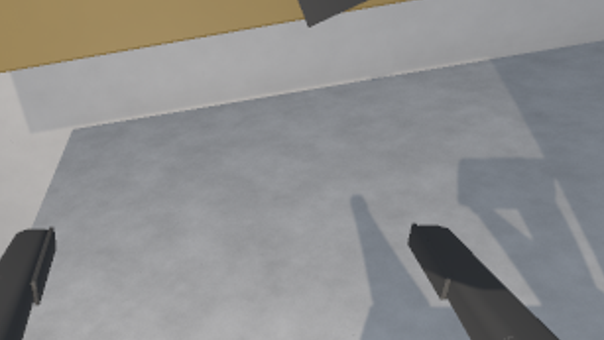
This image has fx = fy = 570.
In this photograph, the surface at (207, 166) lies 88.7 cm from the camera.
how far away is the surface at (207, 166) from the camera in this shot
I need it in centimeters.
88.7 cm.
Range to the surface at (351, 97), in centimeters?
Roughly 107.1 cm.
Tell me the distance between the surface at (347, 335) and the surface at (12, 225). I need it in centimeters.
Roughly 87.4 cm.
